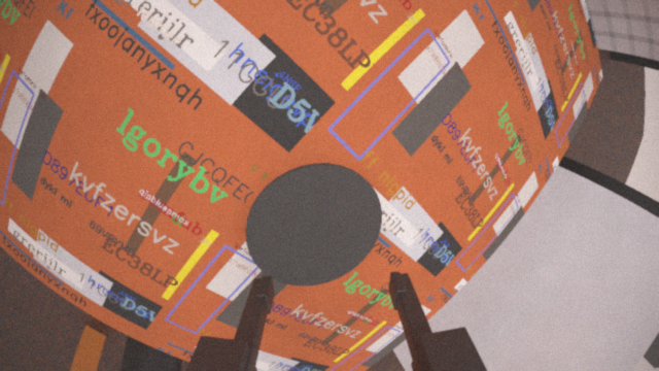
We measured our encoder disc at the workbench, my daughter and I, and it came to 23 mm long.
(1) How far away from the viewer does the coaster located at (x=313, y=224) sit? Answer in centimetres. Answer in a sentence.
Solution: The camera is separated from the coaster located at (x=313, y=224) by 16.7 cm.
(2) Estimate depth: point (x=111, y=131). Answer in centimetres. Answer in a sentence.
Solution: Point (x=111, y=131) is at a depth of 11.2 cm.
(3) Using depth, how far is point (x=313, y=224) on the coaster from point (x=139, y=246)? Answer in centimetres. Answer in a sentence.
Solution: The Euclidean distance from point (x=313, y=224) on the coaster to point (x=139, y=246) measures 11.4 cm.
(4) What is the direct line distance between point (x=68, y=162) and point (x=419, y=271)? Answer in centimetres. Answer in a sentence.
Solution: Measured point to point, point (x=68, y=162) and point (x=419, y=271) are 27.6 cm apart.
